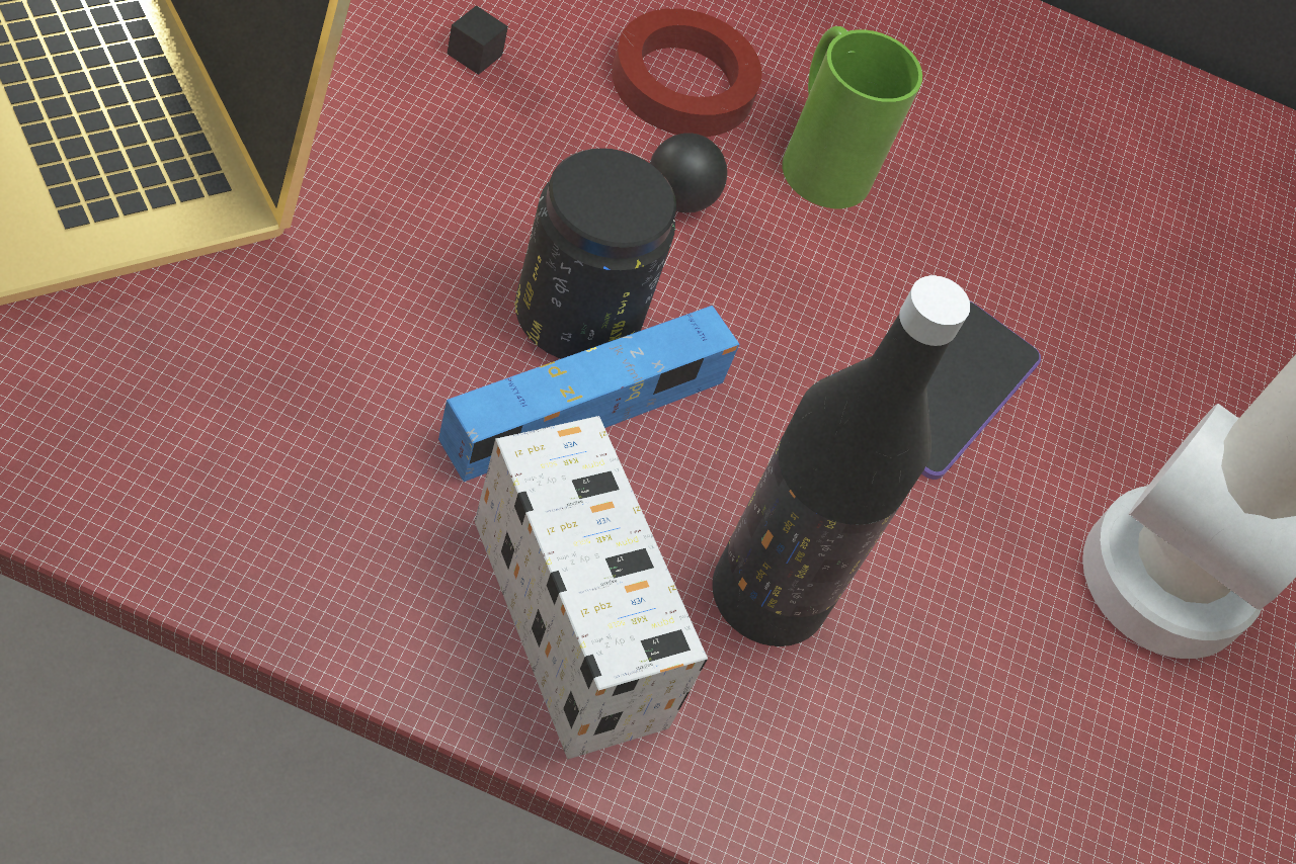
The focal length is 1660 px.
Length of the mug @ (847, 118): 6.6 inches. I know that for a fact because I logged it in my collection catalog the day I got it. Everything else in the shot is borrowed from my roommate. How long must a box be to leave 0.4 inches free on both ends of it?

7.4 inches

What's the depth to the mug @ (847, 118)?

approximately 59.5 inches

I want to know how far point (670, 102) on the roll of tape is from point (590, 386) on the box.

approximately 14.8 inches

